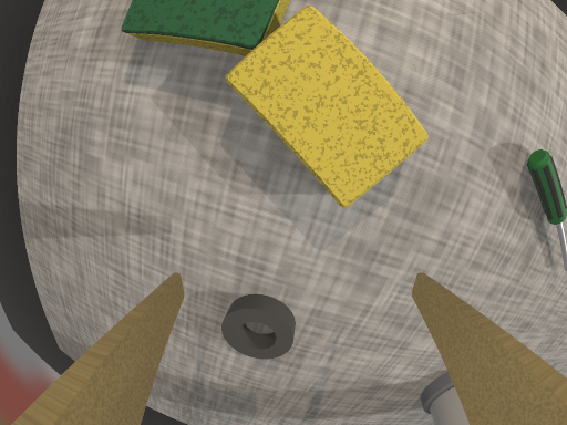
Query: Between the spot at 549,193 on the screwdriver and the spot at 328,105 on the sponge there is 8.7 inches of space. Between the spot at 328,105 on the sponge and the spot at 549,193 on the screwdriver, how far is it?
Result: 8.7 inches
